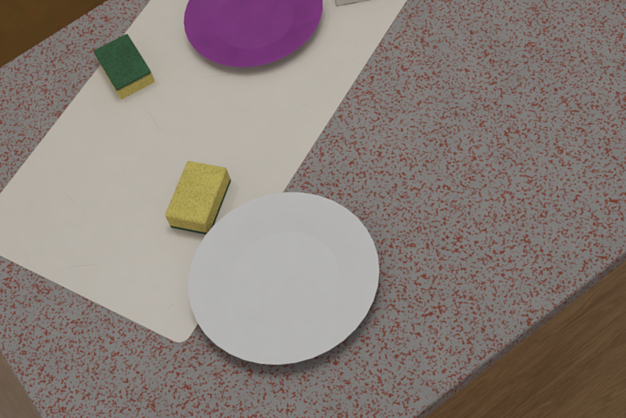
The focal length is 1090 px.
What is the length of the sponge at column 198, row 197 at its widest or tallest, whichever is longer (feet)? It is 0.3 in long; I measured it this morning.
About 0.3 ft, going by the photo. Is 0.3 in a typo?
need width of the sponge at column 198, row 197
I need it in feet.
About 0.2 ft across.
